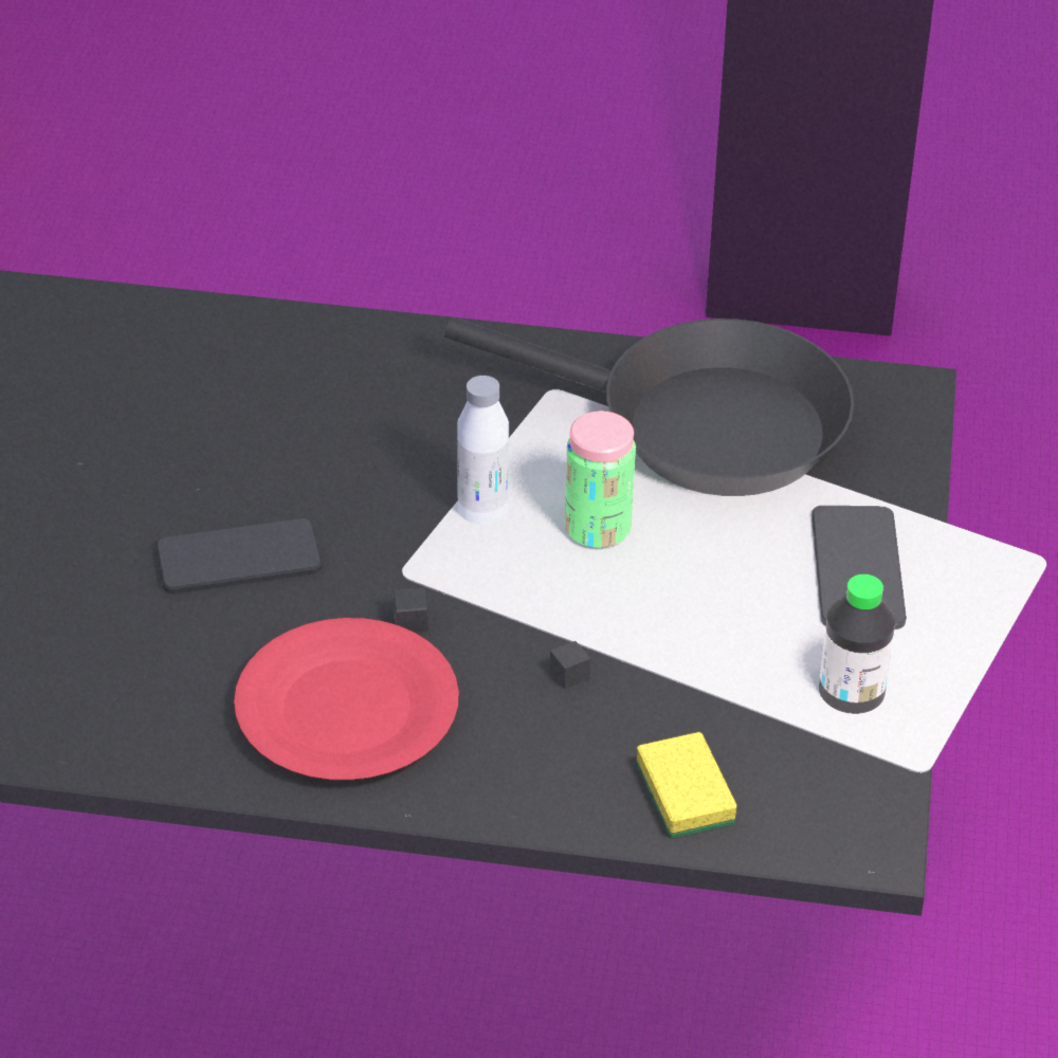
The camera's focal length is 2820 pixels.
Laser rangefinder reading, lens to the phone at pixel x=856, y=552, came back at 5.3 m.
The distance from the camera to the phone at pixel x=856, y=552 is 5.3 m.
